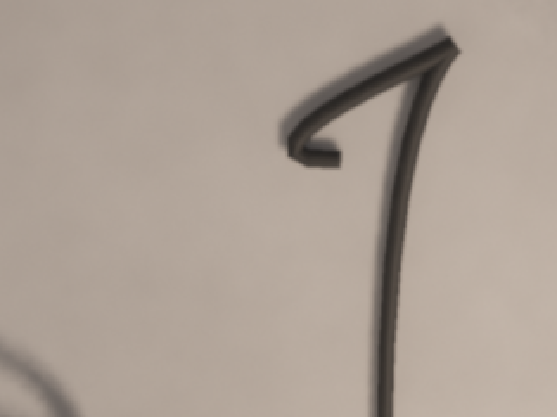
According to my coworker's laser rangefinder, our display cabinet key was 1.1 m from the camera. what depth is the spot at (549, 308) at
0.283 m.
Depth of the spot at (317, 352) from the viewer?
Maybe 0.293 m.
